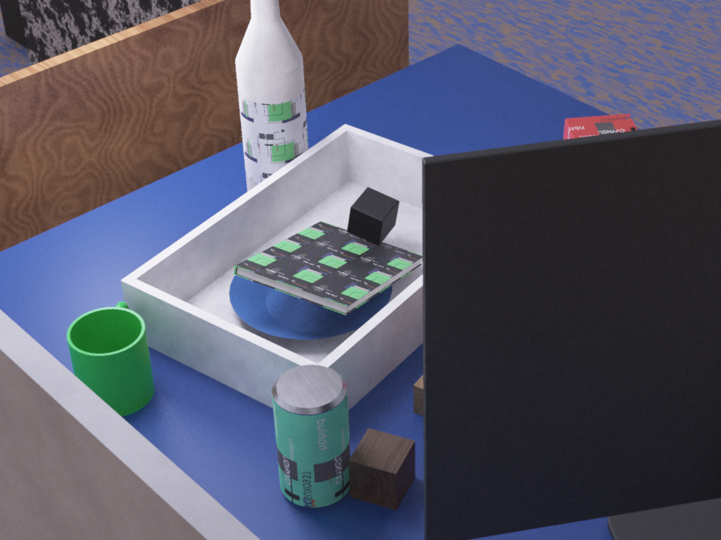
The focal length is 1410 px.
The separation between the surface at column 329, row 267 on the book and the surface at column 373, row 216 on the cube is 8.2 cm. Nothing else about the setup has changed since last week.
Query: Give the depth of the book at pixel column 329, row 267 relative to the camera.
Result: The camera is 129.8 cm from the book at pixel column 329, row 267.
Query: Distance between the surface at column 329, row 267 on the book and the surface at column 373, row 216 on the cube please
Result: Straight line: 8.2 cm.
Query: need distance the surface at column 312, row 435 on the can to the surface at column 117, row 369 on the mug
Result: Straight line: 20.9 cm.
